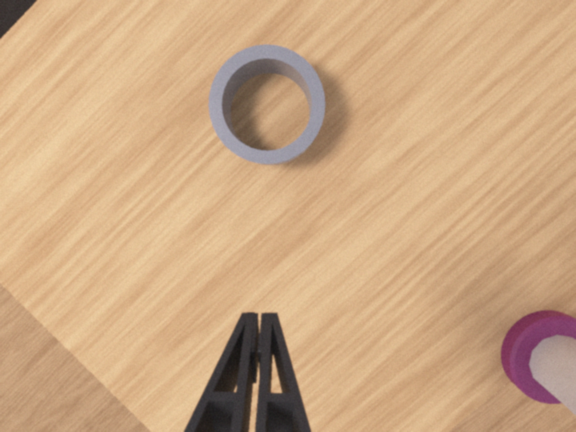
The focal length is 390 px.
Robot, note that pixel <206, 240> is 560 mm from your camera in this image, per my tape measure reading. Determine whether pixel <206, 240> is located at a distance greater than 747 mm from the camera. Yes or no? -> no
